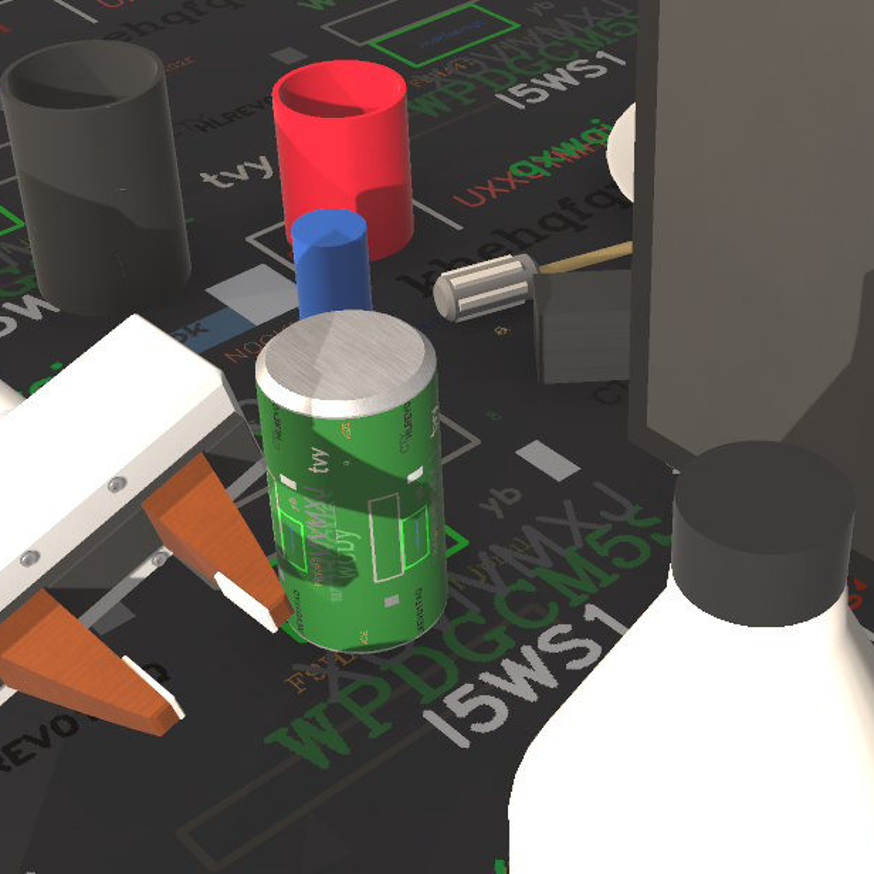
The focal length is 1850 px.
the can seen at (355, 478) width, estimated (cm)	6
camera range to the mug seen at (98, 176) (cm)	87
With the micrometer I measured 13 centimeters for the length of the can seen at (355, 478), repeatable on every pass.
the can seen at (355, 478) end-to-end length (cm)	13
